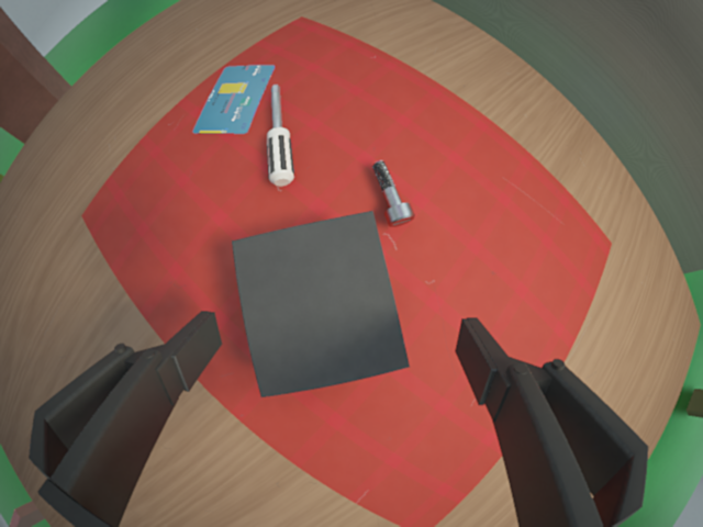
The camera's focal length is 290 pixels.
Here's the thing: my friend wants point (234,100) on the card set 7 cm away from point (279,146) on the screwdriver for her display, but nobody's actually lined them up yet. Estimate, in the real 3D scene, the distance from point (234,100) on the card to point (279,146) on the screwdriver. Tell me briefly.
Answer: About 8.7 cm.
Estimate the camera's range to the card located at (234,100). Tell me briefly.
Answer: I'd say 20.9 cm.
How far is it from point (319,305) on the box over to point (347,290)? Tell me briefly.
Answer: Roughly 1.5 cm.
